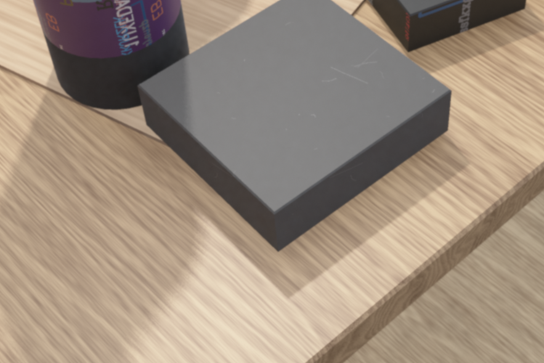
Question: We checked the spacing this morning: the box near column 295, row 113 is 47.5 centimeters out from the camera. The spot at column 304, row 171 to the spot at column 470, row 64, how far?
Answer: 12.3 centimeters

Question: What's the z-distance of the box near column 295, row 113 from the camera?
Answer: 47.5 centimeters

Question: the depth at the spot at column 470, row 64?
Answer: 52.9 centimeters

